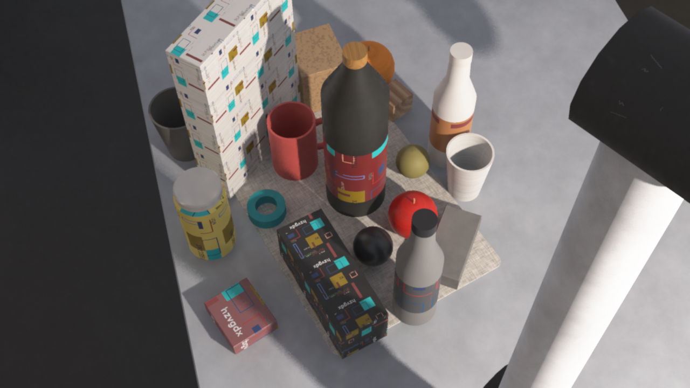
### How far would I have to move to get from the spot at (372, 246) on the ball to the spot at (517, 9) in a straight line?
56.1 cm

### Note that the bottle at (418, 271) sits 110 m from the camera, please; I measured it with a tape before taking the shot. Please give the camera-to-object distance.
About 105.9 cm, going by the photo. Is 110 m a typo?

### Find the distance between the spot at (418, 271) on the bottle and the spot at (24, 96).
149.3 cm

